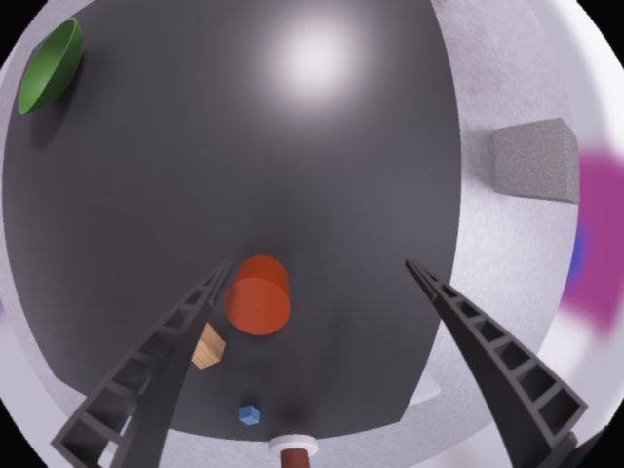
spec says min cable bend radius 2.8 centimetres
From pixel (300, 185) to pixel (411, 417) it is 258.9 centimetres.
